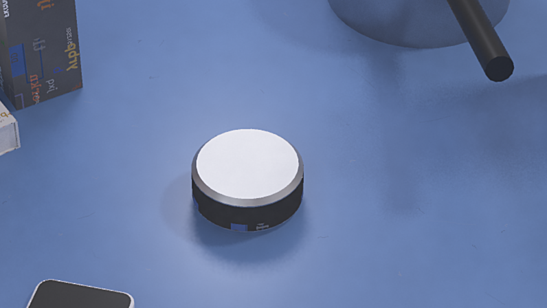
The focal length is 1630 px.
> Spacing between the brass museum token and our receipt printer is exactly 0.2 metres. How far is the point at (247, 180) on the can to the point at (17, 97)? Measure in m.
0.22
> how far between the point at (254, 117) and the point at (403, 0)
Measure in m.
0.16
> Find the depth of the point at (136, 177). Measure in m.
1.27
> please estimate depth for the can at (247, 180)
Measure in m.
1.22
